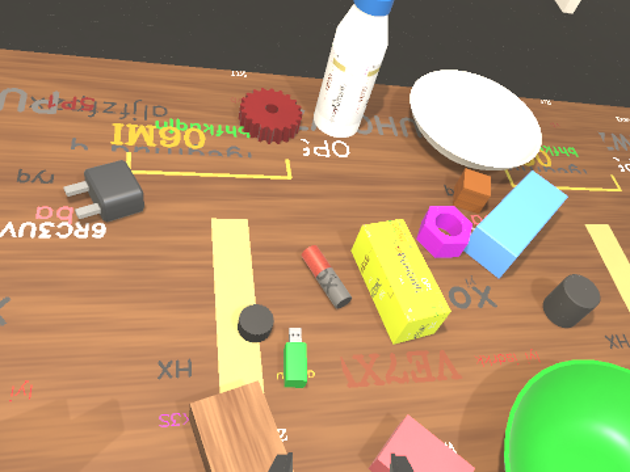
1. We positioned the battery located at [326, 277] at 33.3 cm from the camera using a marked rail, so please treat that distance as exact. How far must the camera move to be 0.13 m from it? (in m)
0.203 m
